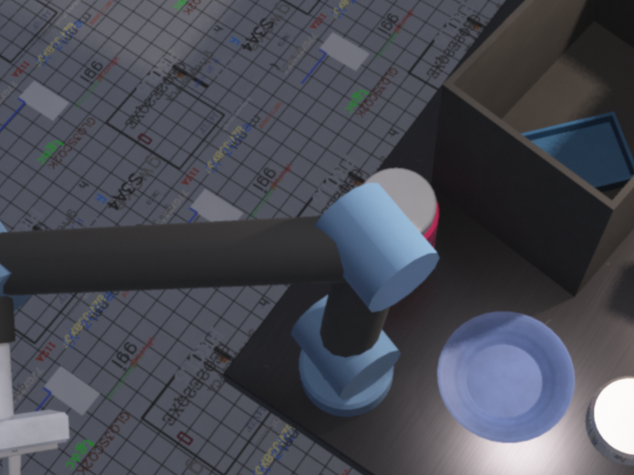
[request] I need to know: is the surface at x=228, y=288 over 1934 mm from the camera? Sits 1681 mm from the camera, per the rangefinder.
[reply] nope
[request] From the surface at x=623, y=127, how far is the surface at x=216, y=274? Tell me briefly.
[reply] Straight line: 469 mm.
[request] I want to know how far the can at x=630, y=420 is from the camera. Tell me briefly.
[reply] 979 mm from the camera.
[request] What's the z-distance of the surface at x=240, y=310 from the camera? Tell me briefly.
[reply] 1667 mm.
